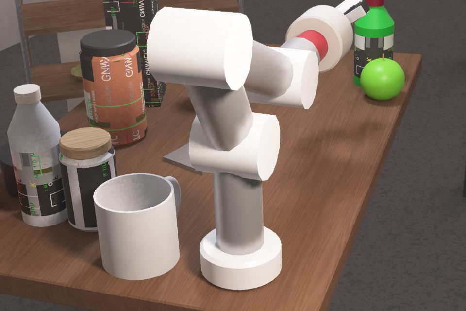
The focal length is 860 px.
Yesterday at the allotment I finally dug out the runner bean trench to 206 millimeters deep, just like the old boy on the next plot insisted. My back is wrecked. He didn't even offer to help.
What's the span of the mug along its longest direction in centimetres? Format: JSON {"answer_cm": 12.2}
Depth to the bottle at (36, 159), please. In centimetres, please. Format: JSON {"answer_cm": 101.1}
